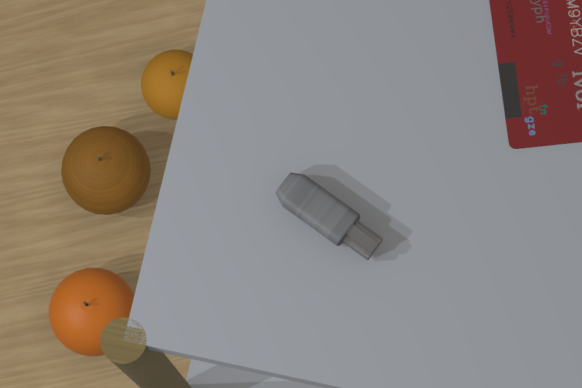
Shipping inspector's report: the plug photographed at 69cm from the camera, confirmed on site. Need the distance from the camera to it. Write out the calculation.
Depth = 69.0 cm (from the question)
No estimate is needed, so the answer is 69.0 cm.
